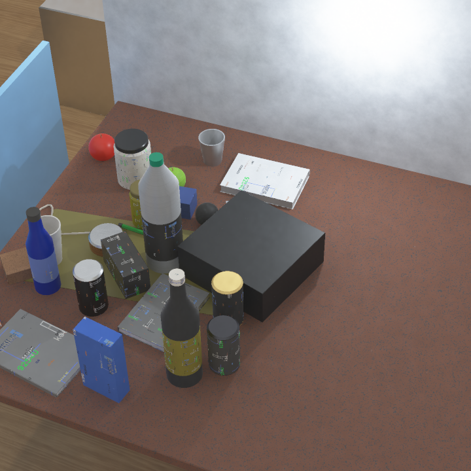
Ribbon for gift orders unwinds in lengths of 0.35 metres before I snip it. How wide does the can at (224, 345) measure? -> approx. 0.06 metres
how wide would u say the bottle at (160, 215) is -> approx. 0.09 metres
